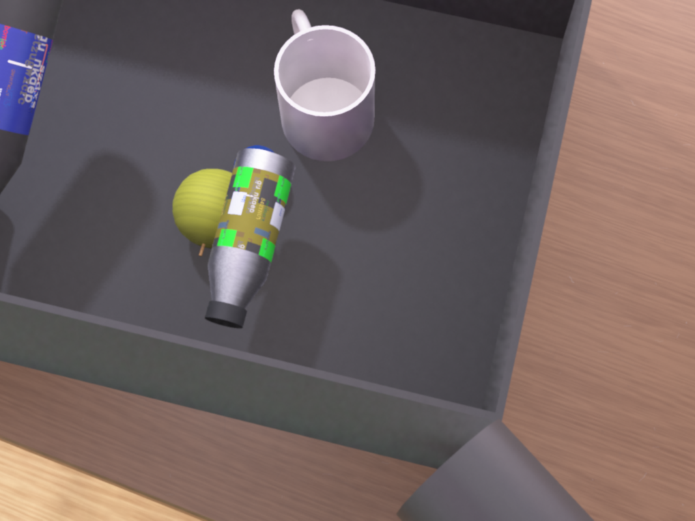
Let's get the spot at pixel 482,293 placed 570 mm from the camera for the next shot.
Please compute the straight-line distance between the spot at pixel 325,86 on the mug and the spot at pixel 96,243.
About 238 mm apart.

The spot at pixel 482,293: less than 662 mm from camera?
No

